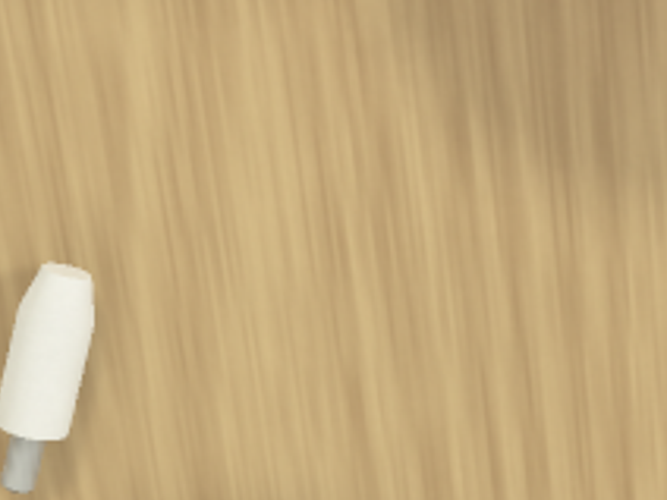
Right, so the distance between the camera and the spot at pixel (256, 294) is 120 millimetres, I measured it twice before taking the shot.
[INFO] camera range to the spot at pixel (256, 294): 120 millimetres
